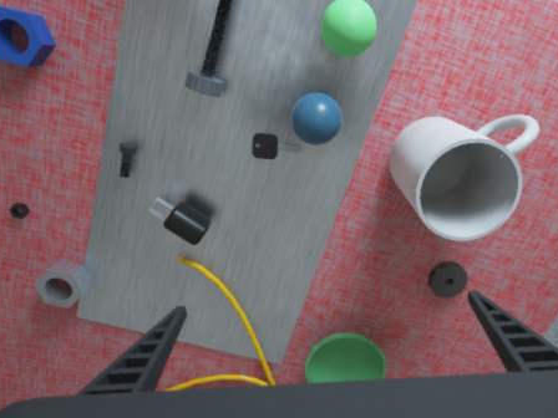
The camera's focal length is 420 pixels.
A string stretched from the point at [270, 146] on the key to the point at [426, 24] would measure 16.7 centimetres.
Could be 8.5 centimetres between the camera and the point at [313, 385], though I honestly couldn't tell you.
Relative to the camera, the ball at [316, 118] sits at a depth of 33.1 centimetres.
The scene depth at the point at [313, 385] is 8 centimetres.
